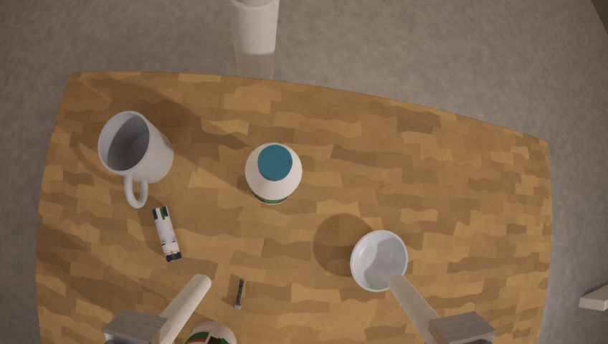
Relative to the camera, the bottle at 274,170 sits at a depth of 23.6 cm.
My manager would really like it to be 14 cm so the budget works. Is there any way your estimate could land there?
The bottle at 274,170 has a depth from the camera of 23.6 cm.
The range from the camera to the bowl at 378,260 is 36.6 cm.
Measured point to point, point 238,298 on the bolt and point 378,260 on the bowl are 19.5 cm apart.
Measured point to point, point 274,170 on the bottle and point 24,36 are 194.7 cm apart.
